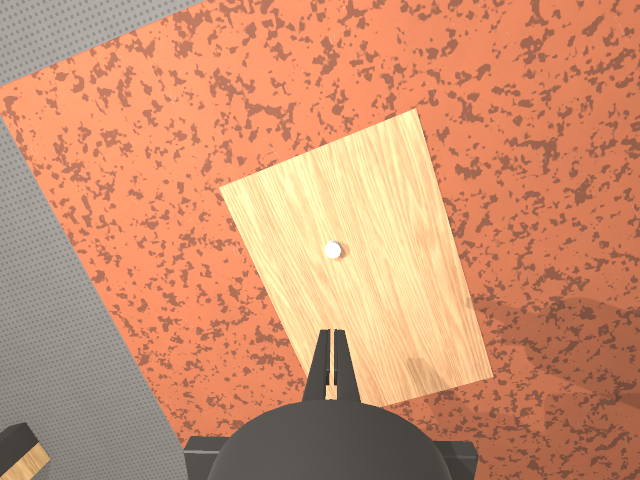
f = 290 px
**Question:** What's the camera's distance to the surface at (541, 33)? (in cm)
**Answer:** 26.6

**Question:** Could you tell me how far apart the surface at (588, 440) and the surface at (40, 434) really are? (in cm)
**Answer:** 188.4

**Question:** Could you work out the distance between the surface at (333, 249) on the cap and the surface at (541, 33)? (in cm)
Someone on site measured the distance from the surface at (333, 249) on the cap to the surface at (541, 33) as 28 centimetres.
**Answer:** 28

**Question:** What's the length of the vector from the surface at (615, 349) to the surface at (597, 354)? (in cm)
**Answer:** 2

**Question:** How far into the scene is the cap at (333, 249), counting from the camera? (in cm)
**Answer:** 31.6

